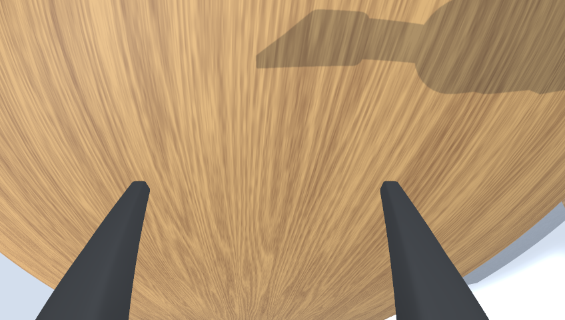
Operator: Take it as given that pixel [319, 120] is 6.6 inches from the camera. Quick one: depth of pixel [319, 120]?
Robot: 6.6 inches
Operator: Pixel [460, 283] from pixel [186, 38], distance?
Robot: 5.9 inches
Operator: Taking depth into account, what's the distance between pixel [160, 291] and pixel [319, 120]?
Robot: 19.1 inches
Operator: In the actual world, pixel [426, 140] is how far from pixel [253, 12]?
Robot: 5.5 inches
